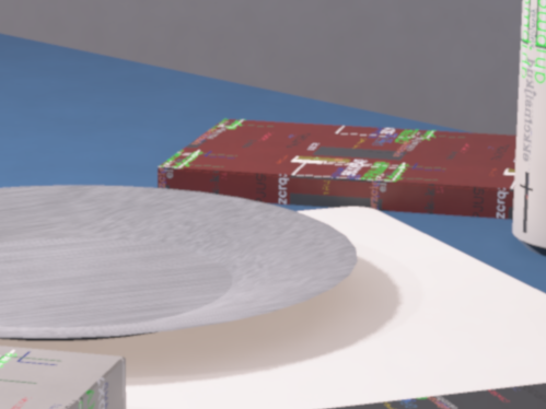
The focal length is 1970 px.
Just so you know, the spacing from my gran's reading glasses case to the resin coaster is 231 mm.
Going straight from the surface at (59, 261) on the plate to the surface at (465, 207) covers 217 mm.
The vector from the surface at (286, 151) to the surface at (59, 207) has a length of 162 mm.
